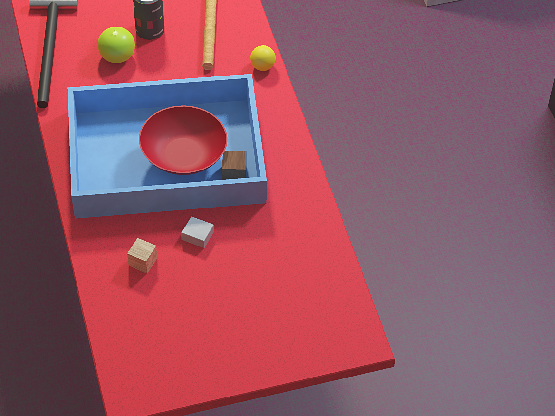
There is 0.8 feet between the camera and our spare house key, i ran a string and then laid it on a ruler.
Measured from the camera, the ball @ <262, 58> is 10.7 feet away.
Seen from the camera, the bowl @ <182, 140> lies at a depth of 10.3 feet.
